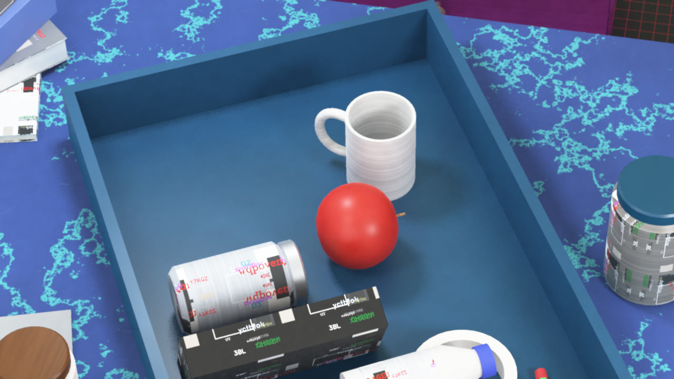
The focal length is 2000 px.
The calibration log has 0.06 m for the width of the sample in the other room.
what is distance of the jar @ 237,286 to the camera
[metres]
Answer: ~1.86 m
